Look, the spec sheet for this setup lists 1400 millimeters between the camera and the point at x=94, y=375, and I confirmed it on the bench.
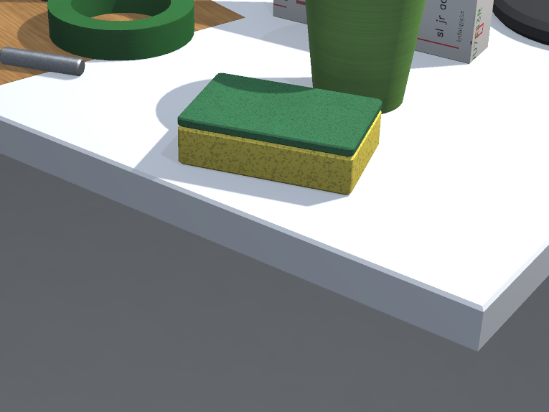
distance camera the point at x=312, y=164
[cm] 57.1 centimetres.
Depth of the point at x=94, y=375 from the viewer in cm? 140 centimetres.
